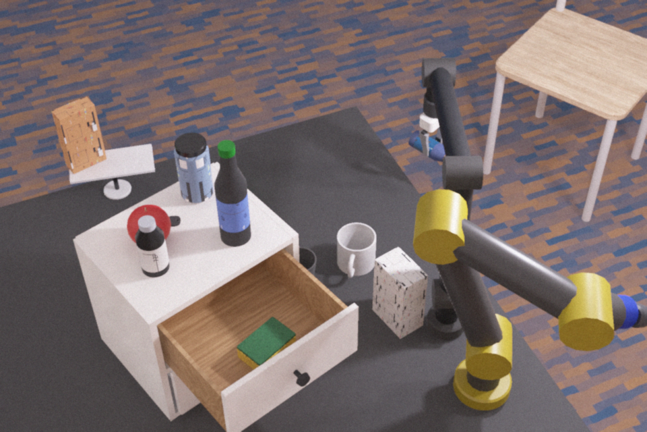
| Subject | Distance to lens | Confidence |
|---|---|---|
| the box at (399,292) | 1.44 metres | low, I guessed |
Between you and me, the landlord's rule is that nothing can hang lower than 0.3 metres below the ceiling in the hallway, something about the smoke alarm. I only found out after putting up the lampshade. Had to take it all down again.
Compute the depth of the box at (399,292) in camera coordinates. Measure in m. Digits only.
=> 1.97
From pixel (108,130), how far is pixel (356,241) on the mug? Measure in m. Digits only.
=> 1.58
